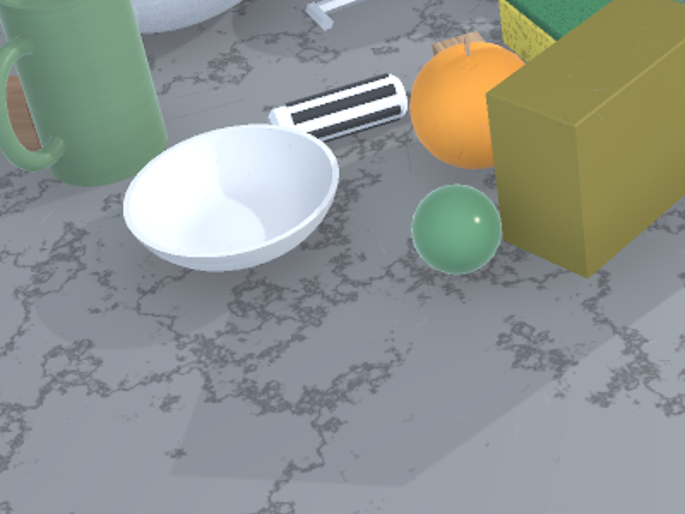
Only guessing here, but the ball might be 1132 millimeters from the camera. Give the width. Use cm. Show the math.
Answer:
Distance ≈ 66.7 cm
Opposite edges: (411, 229), (500, 229)
Size in the image = 500 - 411 = 89 px
Focal length ≈ 1540 px
Physical size = distance · size in the image / focal length = 66.7 · 89 / 1540 = 3.9 cm
